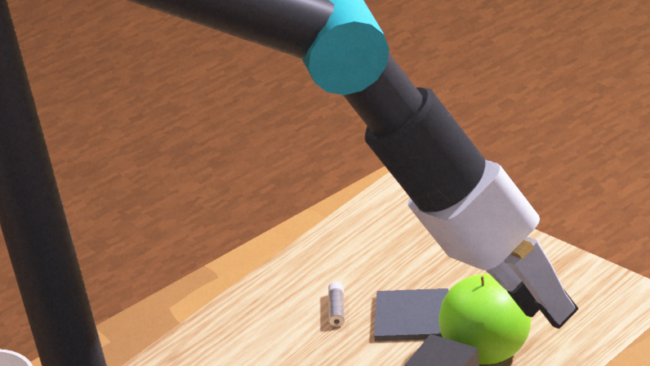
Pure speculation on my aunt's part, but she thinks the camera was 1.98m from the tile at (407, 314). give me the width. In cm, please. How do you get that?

Depth ≈ 222.0 cm
Edges: (376, 316), (438, 313)
Size in pixels = √((438 − 376)² + (316 − 313)²) = 62 px
Focal length ≈ 2450 px
True size = depth × size in pixels ÷ focal length = 222.0 × 62 ÷ 2450 = 5.6 cm
